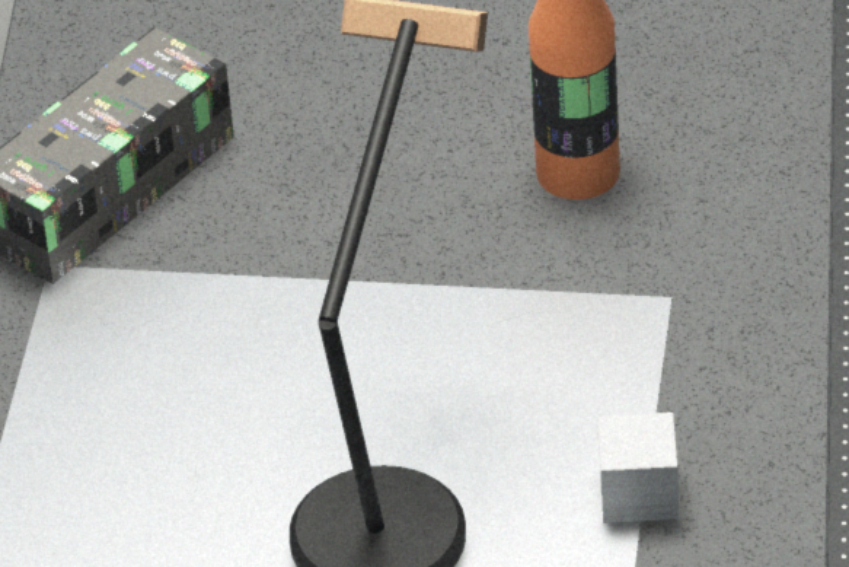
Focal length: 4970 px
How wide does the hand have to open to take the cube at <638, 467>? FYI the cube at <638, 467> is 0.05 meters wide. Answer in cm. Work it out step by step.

Physical size = 5.0 cm (given)
So the width is 5.0 cm.
